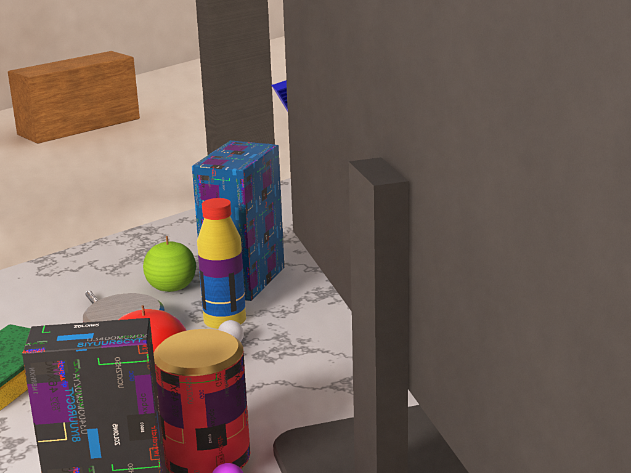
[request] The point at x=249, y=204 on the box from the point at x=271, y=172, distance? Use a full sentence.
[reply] Going straight from the point at x=249, y=204 on the box to the point at x=271, y=172 covers 0.063 m.
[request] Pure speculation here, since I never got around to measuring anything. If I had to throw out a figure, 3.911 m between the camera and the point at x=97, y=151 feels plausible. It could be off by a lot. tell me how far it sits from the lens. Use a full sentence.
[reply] The distance between the lens and the point at x=97, y=151 is 3.686 m.
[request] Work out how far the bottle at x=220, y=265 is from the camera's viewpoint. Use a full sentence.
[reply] The distance from the camera to the bottle at x=220, y=265 is 1.074 m.
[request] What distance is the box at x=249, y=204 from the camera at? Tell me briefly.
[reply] The depth of the box at x=249, y=204 is 1.128 m.
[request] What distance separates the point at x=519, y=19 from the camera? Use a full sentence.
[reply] In camera coordinates, the point at x=519, y=19 has a depth of 0.51 m.
